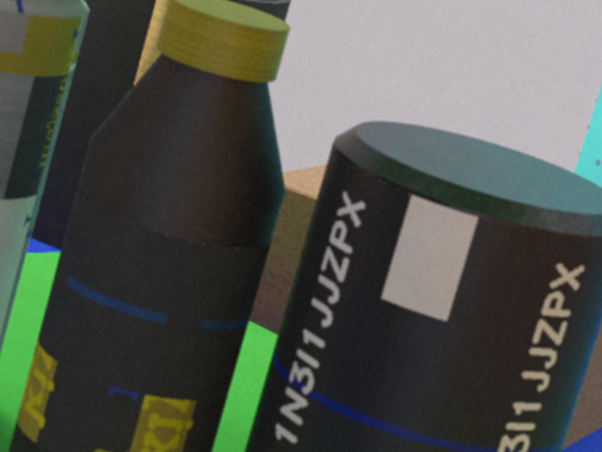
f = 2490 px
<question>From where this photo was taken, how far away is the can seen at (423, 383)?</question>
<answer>The depth is 567 mm.</answer>
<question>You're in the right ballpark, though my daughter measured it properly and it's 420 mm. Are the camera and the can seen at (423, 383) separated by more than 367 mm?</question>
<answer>yes</answer>
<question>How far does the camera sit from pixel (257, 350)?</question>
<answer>It's 585 mm away.</answer>
